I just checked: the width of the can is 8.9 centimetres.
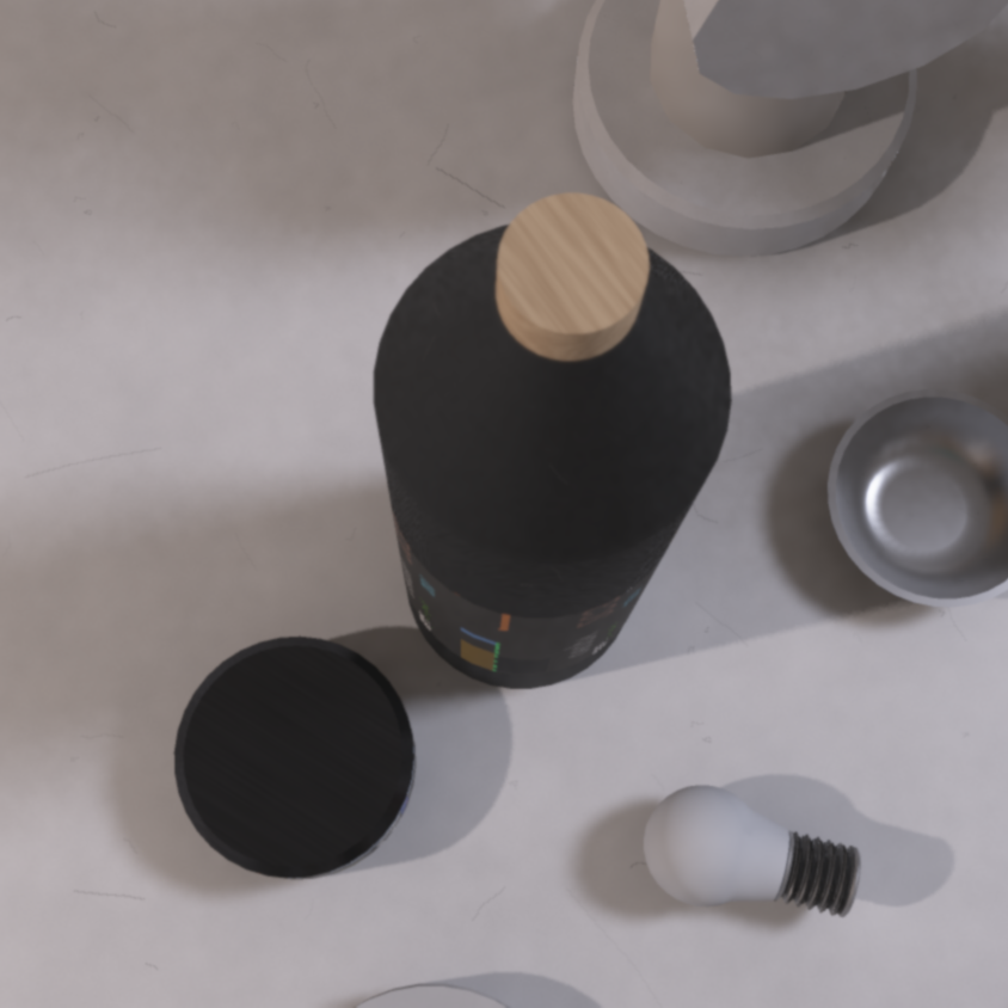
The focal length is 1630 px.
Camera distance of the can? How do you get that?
Physical span = 8.9 cm (given)
Endpoints: (174, 758), (415, 758)
Span in pixels = 415 - 174 = 241 px
Depth = focal length * physical span / span in pixels = 1630 * 8.9 / 241 = 60.2 cm
